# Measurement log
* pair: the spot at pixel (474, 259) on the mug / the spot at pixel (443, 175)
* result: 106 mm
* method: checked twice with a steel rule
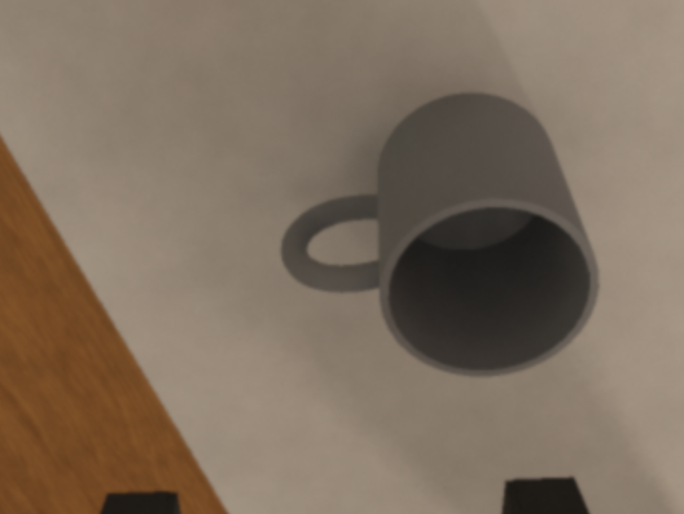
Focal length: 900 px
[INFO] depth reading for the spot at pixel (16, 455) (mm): 1669
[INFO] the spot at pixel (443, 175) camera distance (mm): 374
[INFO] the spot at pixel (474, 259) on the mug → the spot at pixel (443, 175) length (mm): 106
